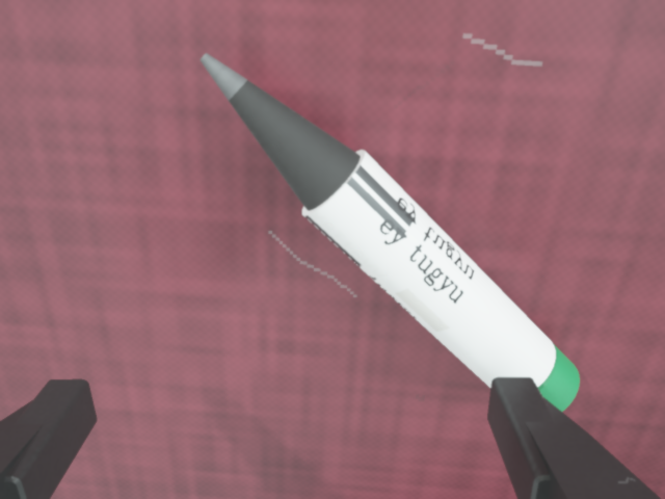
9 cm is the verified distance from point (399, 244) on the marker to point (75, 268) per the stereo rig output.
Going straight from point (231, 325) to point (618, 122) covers 11 cm.
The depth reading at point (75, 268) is 15 cm.
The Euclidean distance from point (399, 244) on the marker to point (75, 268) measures 9 cm.
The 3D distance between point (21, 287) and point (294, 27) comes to 10 cm.
